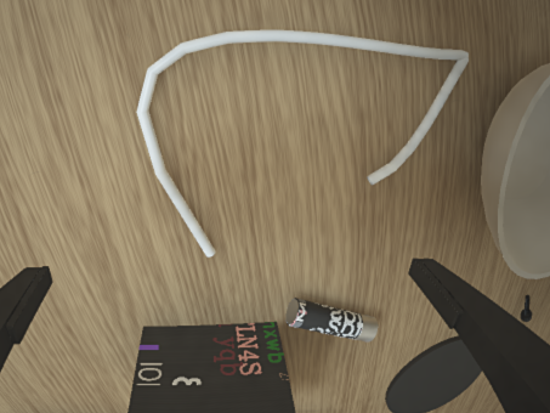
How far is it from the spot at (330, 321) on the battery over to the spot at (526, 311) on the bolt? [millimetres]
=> roughly 164 mm
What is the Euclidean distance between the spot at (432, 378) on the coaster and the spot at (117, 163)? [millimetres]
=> Around 249 mm.
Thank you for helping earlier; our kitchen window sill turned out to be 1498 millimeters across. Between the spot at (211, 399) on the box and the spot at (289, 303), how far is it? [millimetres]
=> It comes to 64 mm.
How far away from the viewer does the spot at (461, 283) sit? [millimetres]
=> It's 98 mm away.
